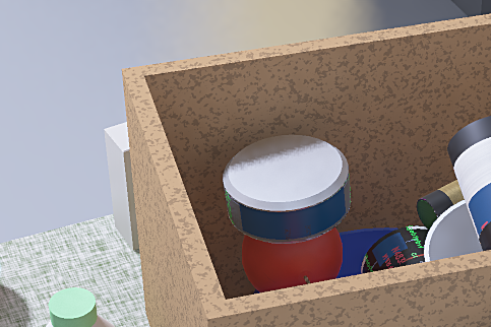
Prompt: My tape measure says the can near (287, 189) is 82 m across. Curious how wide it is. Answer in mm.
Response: It looks closer to 82 mm, so I'd double-check that 82 m.

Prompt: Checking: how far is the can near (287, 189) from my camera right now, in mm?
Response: about 933 mm

